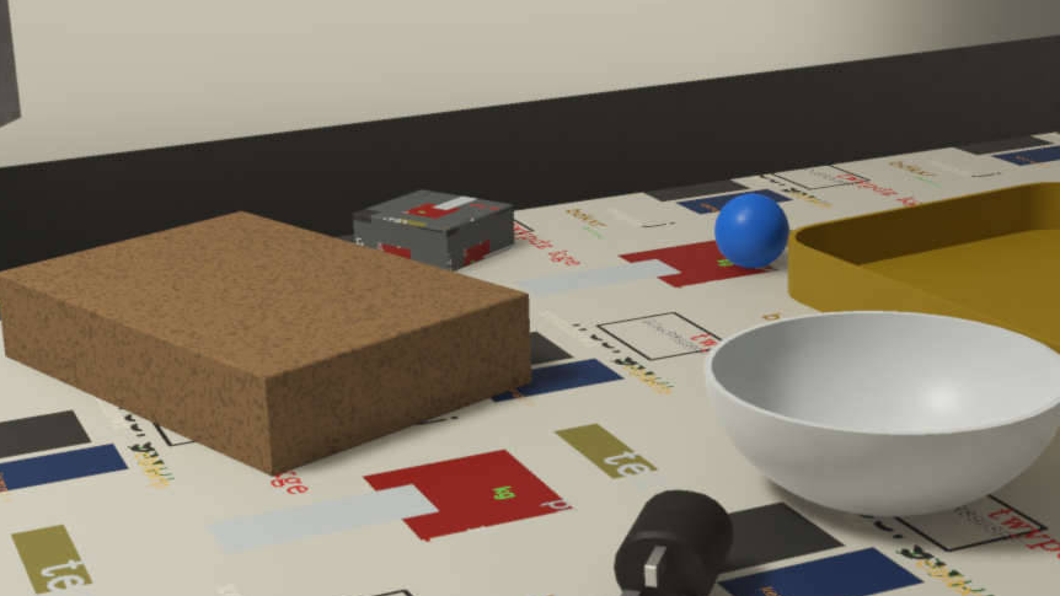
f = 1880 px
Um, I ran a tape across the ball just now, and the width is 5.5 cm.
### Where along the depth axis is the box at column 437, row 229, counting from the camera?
146.1 cm

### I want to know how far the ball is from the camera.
141.4 cm

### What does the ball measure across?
5.5 cm

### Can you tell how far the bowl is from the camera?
111 cm

